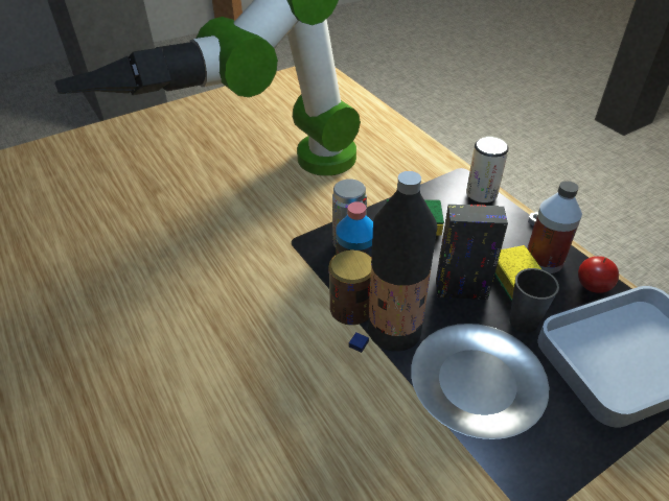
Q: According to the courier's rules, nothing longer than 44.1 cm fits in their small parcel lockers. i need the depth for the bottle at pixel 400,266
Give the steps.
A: Real span ≈ 8.3 cm
Opposite edges: (371, 259), (431, 263)
Apparent span = sqrt((431 - 371)^2 + (263 - 259)^2) = 60 px
Focal length ≈ 570 px
Depth = focal length * real span / apparent span = 570 * 8.3 / 60 = 78.8 cm
